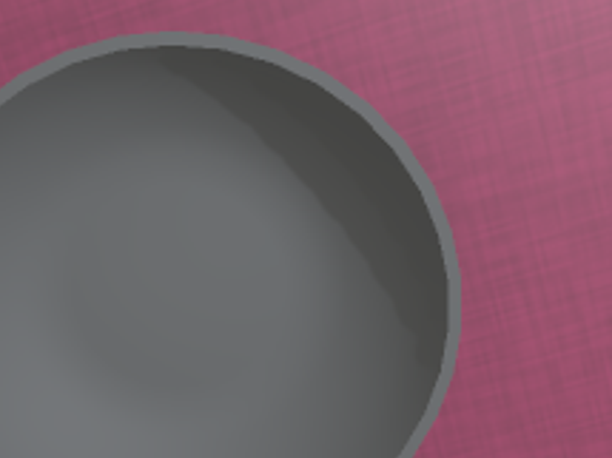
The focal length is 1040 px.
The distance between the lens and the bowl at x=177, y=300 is 27.1 cm.
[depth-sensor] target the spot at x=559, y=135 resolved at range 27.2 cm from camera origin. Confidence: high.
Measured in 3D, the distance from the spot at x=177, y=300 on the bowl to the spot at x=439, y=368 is 6.9 cm.
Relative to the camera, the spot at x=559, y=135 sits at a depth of 27.2 cm.
